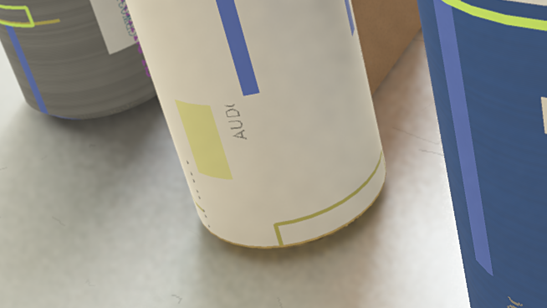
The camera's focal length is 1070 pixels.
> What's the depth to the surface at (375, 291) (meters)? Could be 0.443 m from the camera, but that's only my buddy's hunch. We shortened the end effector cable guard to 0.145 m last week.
0.36
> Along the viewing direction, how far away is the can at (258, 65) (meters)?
0.344
